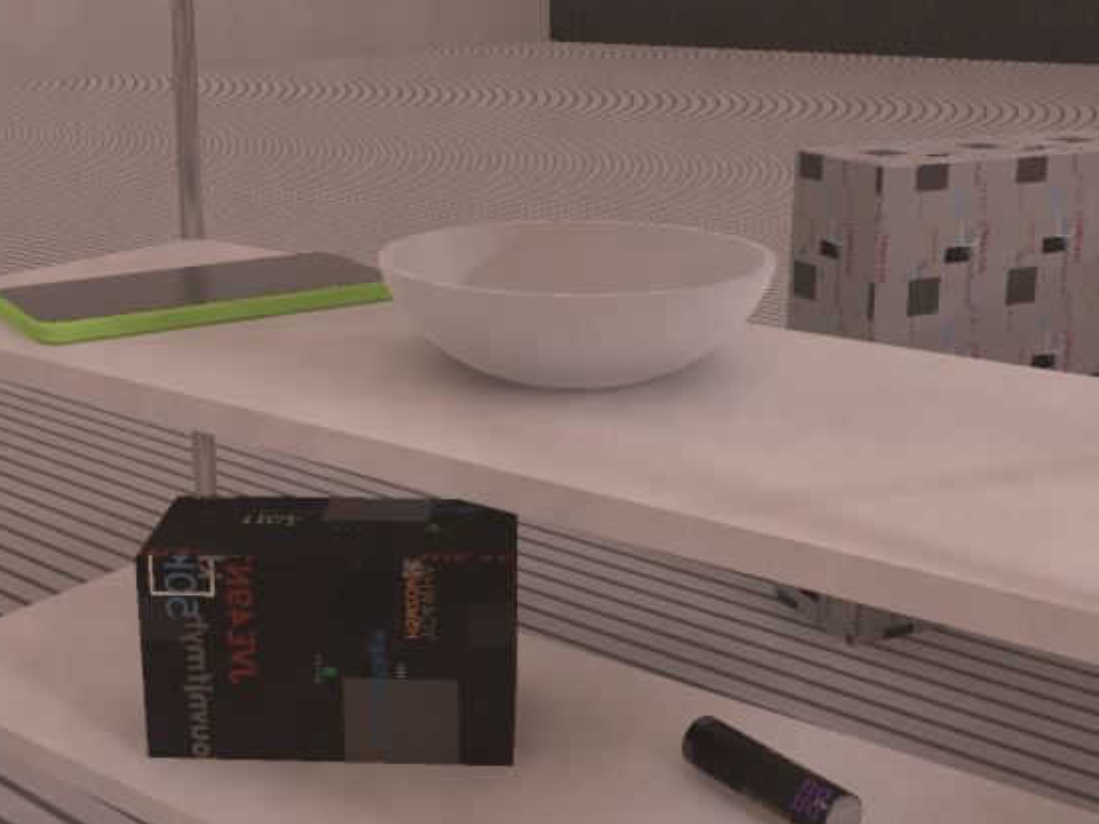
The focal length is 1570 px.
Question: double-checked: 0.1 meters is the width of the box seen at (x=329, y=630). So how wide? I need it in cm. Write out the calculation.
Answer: Actual size = 10.0 cm (your figure)
Answer: 10.0 cm
